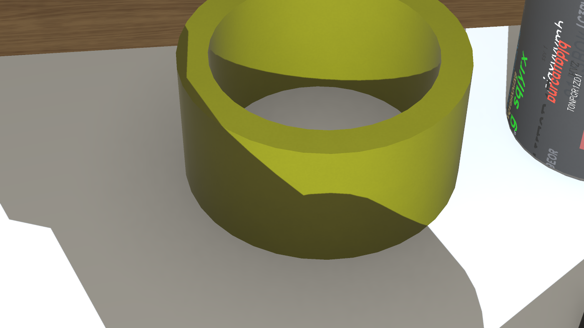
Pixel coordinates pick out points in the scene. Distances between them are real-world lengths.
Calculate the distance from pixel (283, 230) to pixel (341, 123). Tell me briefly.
Roughly 6.8 centimetres in a straight line.
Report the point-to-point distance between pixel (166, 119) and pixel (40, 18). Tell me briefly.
117.9 centimetres or so.
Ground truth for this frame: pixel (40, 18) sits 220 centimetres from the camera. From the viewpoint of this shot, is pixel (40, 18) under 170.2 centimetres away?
No
